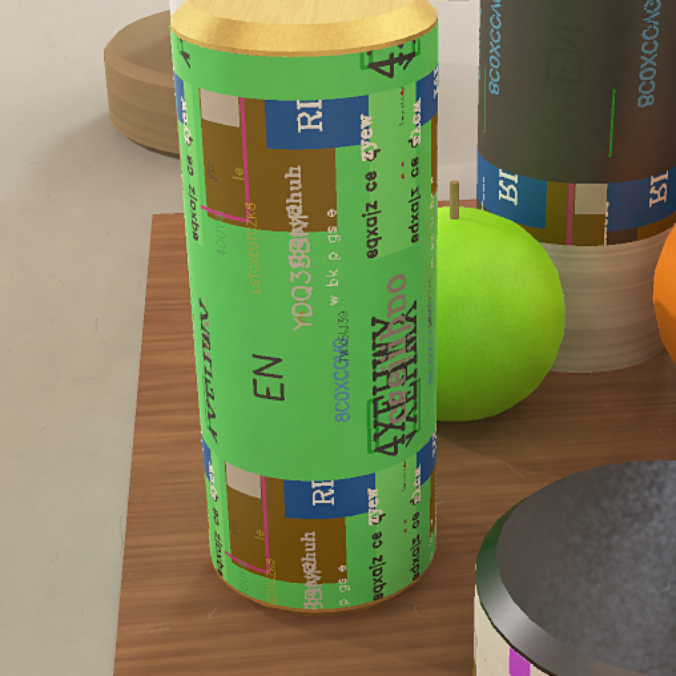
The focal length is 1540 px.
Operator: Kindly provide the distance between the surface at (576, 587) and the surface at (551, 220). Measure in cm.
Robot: 16 centimeters
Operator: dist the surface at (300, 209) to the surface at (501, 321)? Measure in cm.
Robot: 10.8 centimeters
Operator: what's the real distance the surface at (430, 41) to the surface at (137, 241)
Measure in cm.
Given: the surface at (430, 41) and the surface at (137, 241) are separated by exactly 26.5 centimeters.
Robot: 26.5 centimeters
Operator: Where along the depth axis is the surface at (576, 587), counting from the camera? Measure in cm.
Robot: 29.2 centimeters
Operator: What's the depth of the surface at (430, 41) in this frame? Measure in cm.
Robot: 30 centimeters
